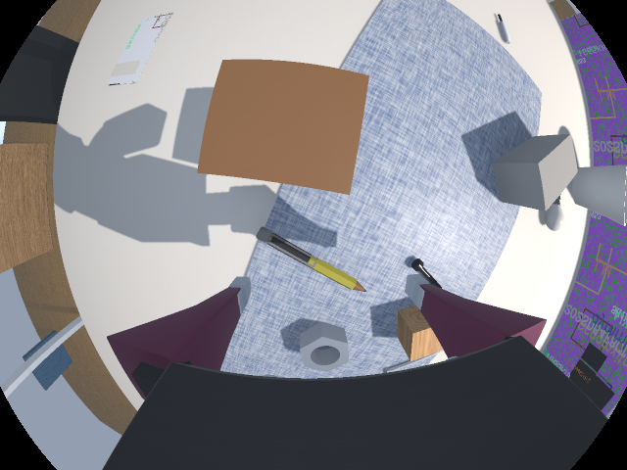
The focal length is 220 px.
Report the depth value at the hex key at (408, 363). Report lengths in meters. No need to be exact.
approx. 0.19m
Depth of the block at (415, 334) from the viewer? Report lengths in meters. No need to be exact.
approx. 0.14m
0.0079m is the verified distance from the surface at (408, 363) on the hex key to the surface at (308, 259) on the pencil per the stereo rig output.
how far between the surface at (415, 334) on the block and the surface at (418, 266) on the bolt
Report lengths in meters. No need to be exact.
approx. 0.05m
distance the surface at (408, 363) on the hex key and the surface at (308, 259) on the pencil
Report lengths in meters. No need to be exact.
0.0079m can't be right. It looks like about 0.16m.
